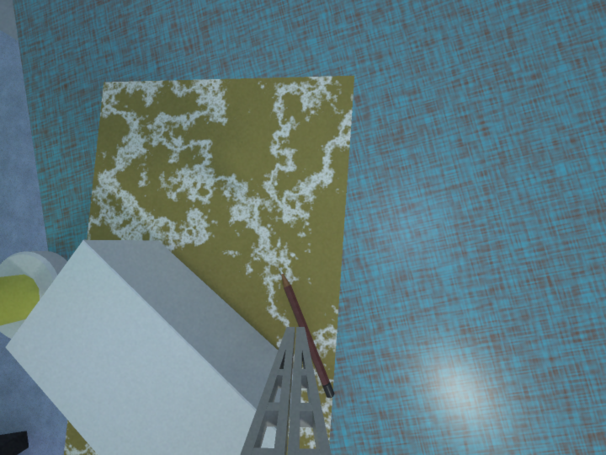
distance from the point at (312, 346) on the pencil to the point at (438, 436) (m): 0.123
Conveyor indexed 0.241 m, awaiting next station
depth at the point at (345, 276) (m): 0.242
